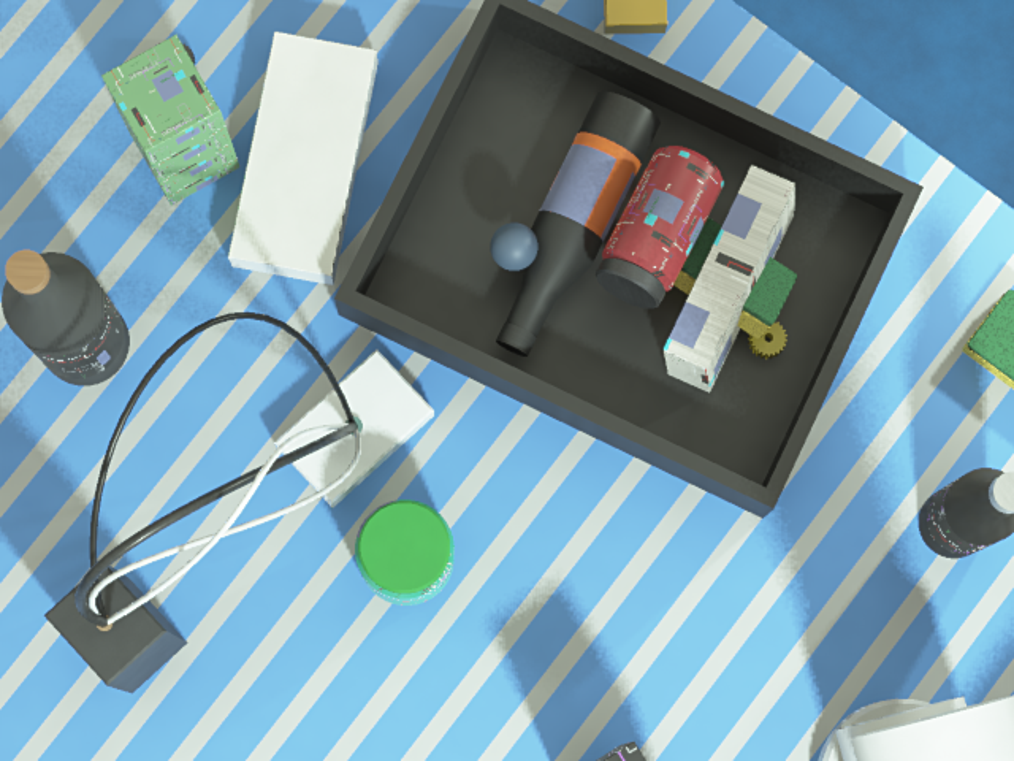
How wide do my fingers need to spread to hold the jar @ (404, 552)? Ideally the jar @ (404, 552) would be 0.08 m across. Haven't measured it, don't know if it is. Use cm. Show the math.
Distance from the camera ≈ 201.3 cm
Edges: (355, 552), (453, 552)
Apparent size = 453 - 355 = 98 px
Focal length ≈ 2520 px
Actual size = distance from the camera * apparent size / focal length = 201.3 * 98 / 2520 = 7.8 cm
